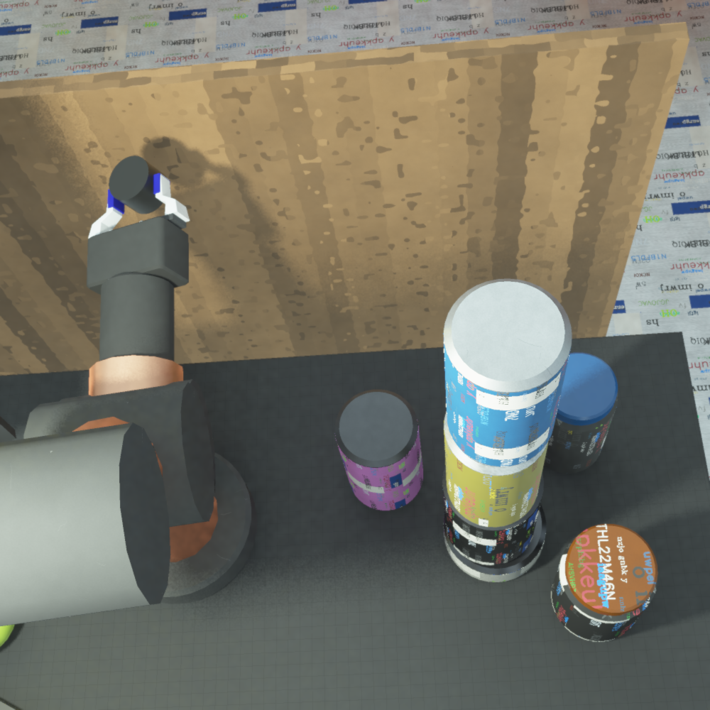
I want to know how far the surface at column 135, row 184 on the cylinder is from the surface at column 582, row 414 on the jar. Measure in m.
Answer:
0.44 meters
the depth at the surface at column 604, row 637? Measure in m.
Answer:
0.8 meters
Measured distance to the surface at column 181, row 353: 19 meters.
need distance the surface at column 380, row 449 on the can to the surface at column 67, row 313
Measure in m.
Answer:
0.67 meters
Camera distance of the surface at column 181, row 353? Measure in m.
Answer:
Roughly 1.43 meters. The 19 meters figure must have the wrong number or unit.
